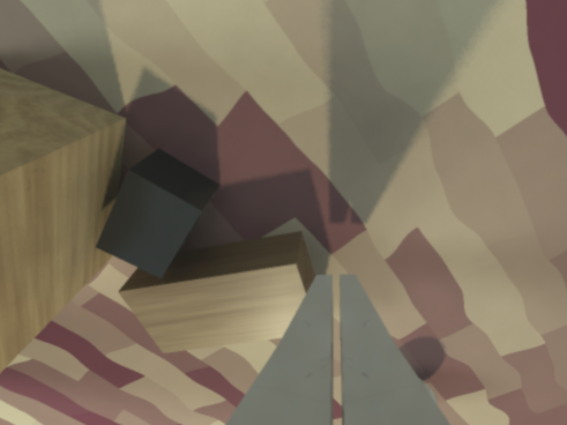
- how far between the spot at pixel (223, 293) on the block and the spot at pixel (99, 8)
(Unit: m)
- 0.094 meters
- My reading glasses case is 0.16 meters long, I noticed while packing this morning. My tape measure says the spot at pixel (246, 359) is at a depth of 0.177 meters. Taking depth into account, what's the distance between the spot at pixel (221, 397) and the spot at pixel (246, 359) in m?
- 0.041 meters
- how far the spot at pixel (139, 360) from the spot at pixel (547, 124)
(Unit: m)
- 0.216 meters
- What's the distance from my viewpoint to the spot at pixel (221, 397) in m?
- 0.198 meters
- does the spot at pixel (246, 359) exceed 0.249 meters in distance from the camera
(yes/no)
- No
